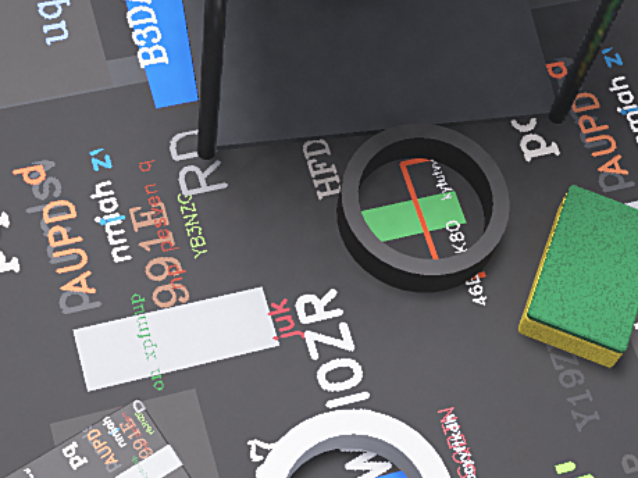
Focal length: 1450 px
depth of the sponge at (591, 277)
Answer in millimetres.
789
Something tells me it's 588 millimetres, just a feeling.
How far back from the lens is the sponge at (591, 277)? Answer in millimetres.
789
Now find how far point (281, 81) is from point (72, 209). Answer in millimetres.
143
